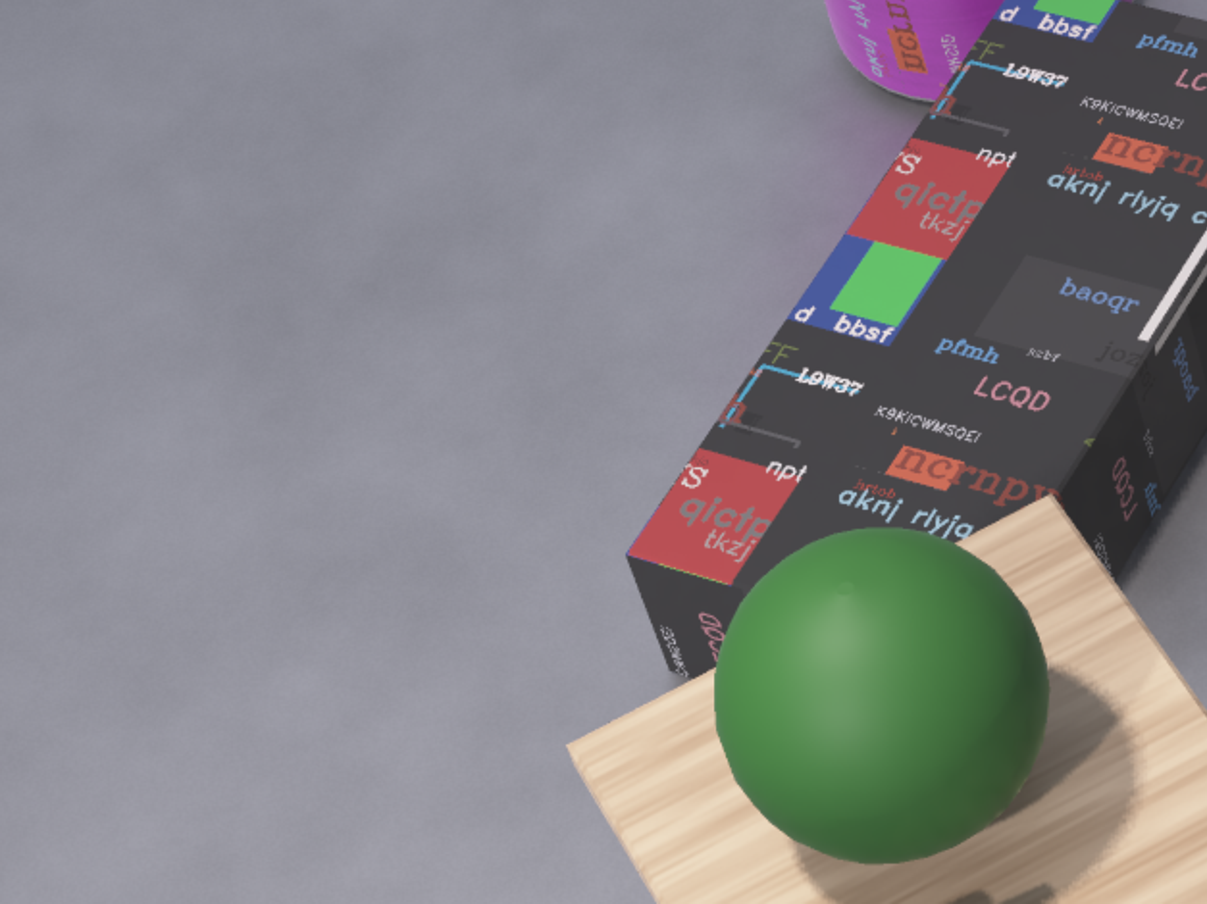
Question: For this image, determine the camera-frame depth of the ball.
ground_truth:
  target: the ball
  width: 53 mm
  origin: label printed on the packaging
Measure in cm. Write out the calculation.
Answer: Physical span = 5.3 cm (as stated)
Opposite edges: (715, 695), (1048, 695)
Apparent span = 1048 - 715 = 333 px
Focal length ≈ 5960 px
Distance from the camera = focal length * physical span / apparent span = 5960 * 5.3 / 333 = 94.9 cm
